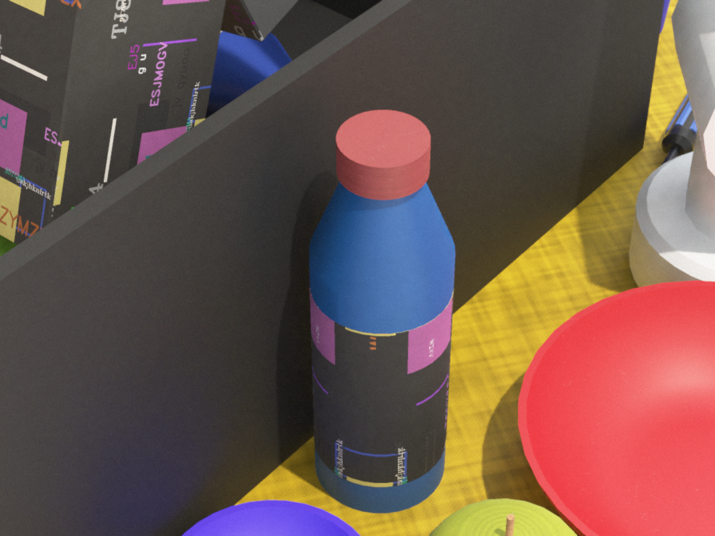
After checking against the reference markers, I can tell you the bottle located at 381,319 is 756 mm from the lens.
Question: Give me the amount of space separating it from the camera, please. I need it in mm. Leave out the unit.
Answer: 756

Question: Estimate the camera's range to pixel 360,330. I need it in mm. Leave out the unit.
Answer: 763

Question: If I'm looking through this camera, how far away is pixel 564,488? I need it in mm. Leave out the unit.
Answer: 829

